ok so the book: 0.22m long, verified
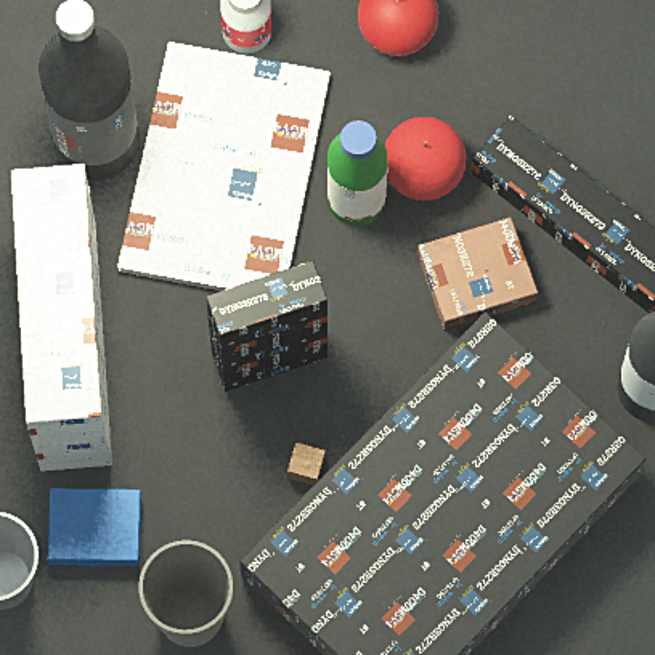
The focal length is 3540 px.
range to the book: 3.19m
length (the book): 0.22m
